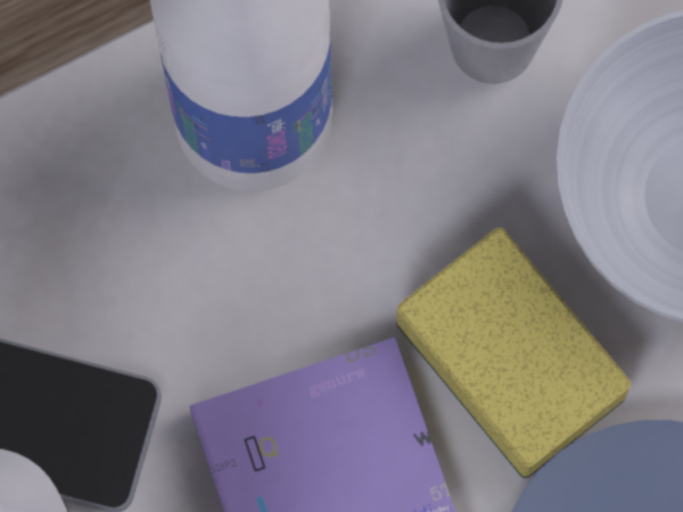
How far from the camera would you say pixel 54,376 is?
Close to 6.1 feet.

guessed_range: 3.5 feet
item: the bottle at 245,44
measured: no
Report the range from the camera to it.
I'd say 5.4 feet.

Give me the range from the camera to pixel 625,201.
Somewhere near 6.2 feet.

